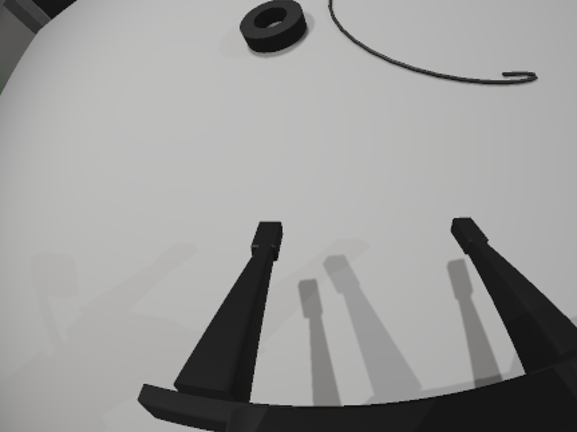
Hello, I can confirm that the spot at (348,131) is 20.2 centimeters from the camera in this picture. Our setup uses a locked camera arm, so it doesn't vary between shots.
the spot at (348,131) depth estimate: 20.2 centimeters
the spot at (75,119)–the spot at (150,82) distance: 15.5 centimeters
